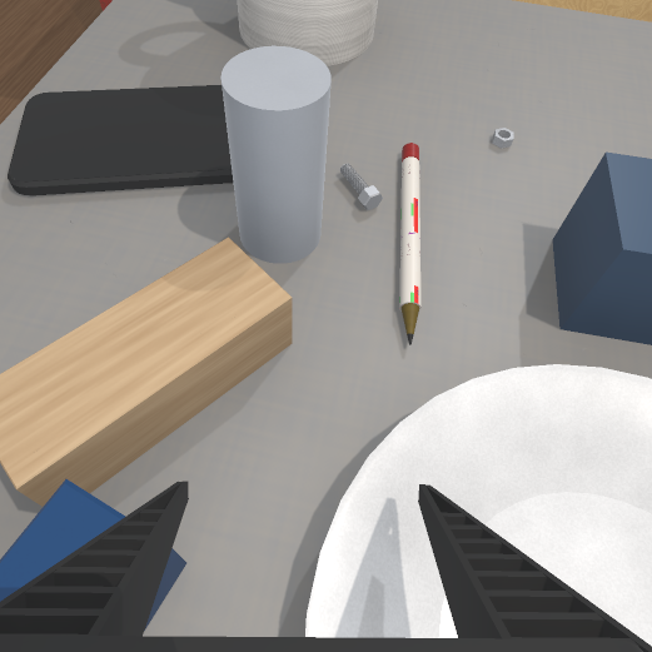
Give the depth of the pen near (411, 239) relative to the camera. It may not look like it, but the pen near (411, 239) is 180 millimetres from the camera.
180 millimetres
